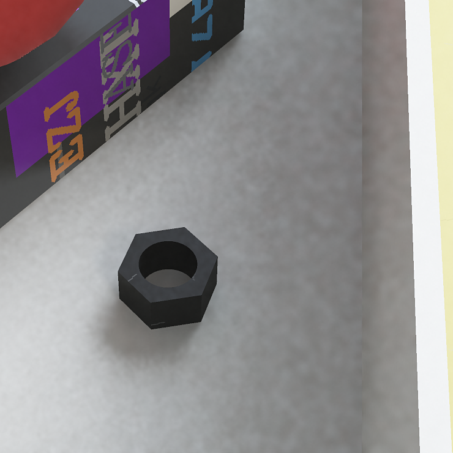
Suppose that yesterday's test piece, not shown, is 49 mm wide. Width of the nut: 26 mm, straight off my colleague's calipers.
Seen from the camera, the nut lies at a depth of 340 mm.
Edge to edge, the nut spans 26 mm.
